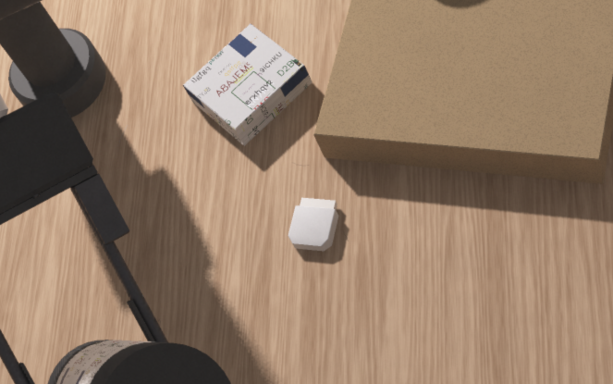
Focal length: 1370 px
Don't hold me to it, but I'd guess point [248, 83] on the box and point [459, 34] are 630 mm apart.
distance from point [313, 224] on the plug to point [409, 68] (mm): 150
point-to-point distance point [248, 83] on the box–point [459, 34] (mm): 183
